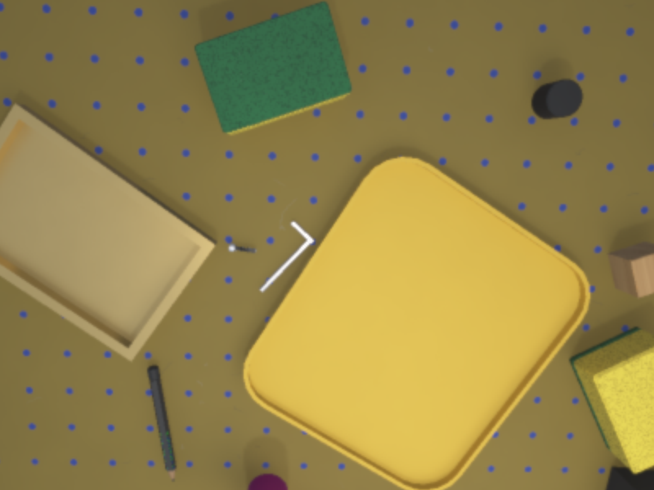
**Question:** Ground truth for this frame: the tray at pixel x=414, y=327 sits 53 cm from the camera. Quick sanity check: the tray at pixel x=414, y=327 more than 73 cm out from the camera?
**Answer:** no

